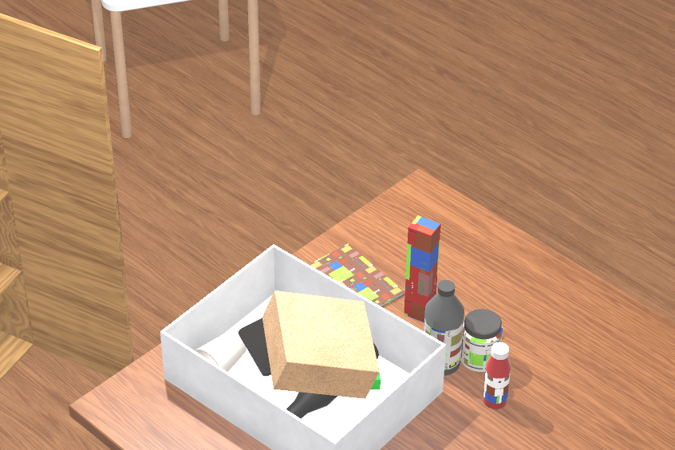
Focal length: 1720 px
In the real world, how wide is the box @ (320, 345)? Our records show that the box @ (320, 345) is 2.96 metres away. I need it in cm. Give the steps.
Distance = 296.0 cm (your figure)
Edge pixels: (266, 339), (374, 350)
Span in pixels = √((374 − 266)² + (350 − 339)²) = 109 px
Real span = distance × span in pixels / focal length = 296.0 × 109 / 1720 = 18.8 cm
